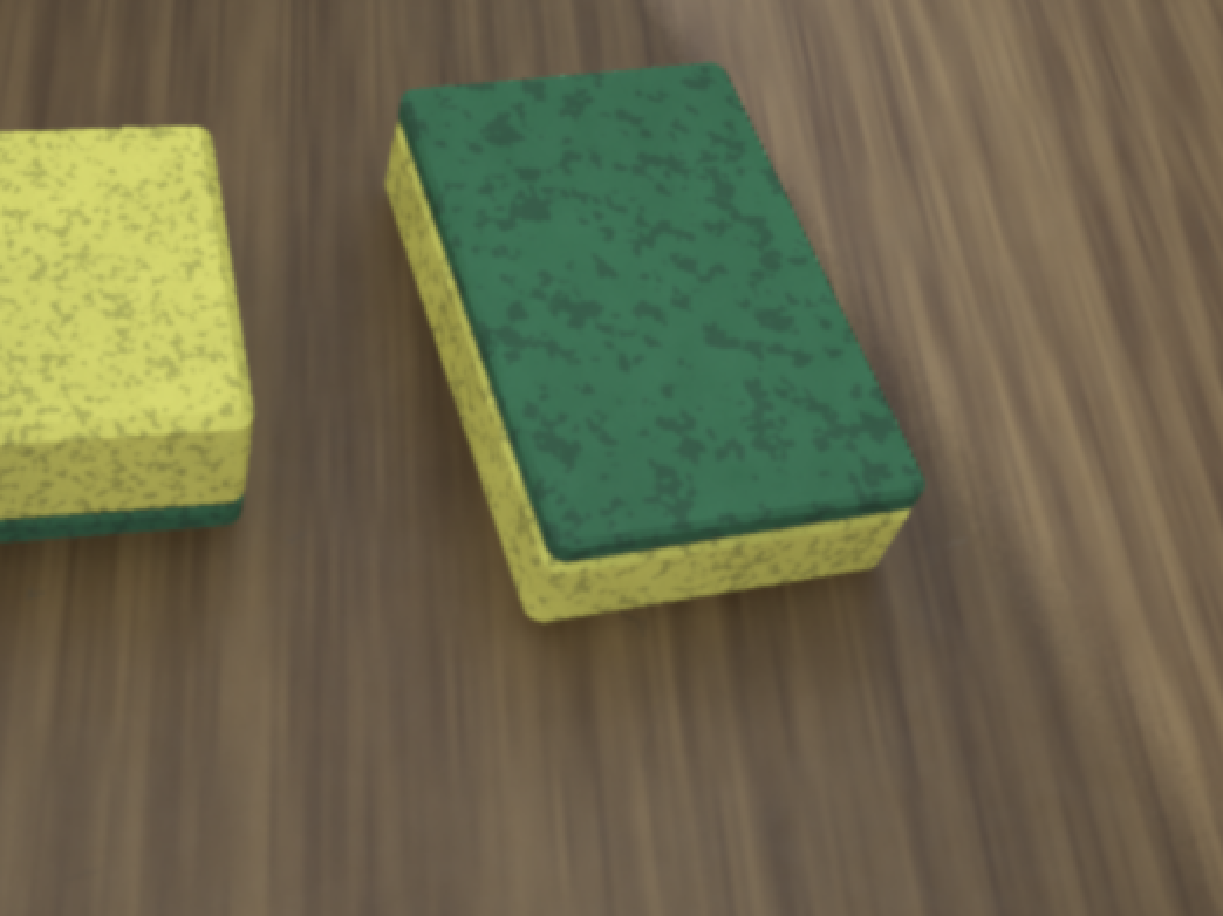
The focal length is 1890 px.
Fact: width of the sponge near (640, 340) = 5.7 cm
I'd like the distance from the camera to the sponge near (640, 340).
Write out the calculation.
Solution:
True size ≈ 5.7 cm (as stated)
Edge pixels: (454, 389), (821, 269)
Apparent size = √((821 − 454)² + (389 − 269)²) = 386 px
Depth = focal length × true size ÷ apparent size = 1890 × 5.7 ÷ 386 = 27.9 cm
